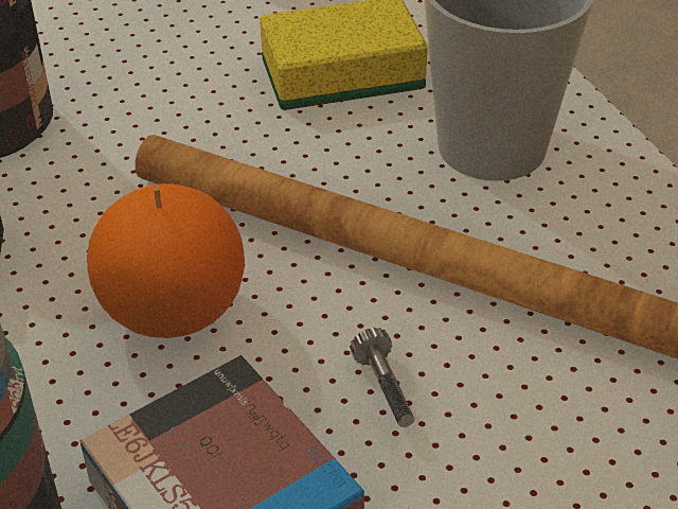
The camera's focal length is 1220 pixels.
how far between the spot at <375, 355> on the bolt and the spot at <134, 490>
0.131 m
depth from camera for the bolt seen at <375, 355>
0.554 m
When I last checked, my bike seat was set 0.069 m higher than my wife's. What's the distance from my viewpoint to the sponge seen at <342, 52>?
0.7 m
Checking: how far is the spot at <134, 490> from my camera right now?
0.481 m
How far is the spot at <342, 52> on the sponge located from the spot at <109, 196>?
0.158 m
